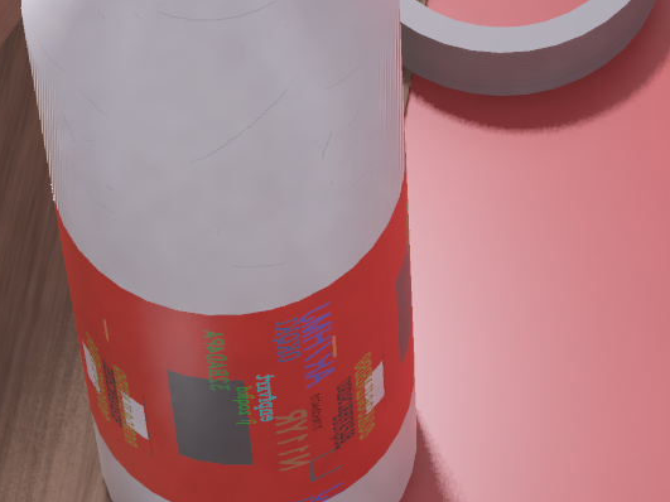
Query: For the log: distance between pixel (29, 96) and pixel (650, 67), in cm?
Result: 17.9 centimeters
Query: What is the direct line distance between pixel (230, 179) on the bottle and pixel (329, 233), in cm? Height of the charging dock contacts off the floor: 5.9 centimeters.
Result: 4.8 centimeters
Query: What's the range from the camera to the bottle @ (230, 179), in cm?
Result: 108.4 centimeters
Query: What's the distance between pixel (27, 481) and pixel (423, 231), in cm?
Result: 13.4 centimeters
